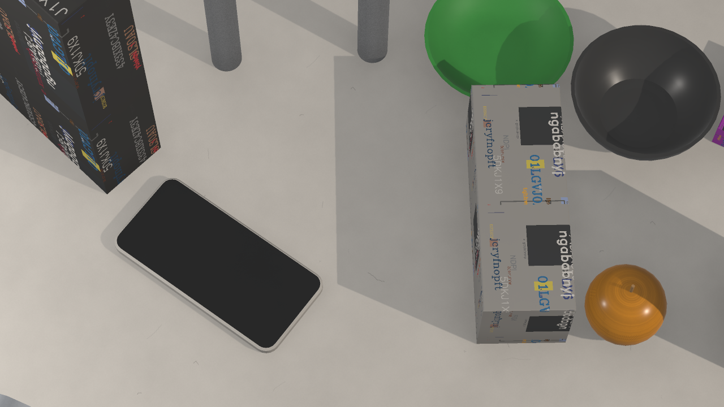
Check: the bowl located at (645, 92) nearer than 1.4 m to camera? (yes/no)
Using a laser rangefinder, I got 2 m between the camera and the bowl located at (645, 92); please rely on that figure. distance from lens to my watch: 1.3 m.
no

